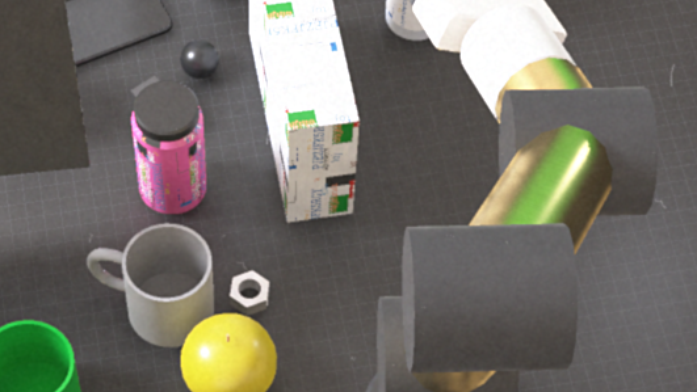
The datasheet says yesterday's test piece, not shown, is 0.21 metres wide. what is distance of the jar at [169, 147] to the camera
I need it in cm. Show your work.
Real size ~ 5.9 cm
Edge pixels: (135, 149), (203, 145)
Apparent size = sqrt((203 - 135)**2 + (149 - 145)**2) = 68 px
Focal length ~ 1960 px
Depth = focal length * real size / apparent size = 1960 * 5.9 / 68 = 170.1 cm
